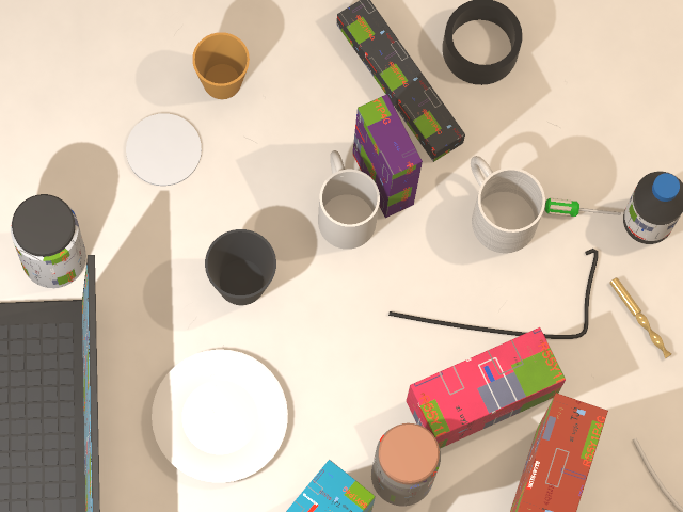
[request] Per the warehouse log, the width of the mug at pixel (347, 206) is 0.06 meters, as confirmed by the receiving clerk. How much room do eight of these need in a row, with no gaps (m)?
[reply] That comes to 0.48 meters.
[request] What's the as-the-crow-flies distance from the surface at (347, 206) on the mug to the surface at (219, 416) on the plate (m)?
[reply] Straight line: 0.25 meters.
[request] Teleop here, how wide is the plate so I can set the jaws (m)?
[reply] 0.13 meters
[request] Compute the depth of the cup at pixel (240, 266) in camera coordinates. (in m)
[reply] The depth is 2.39 meters.
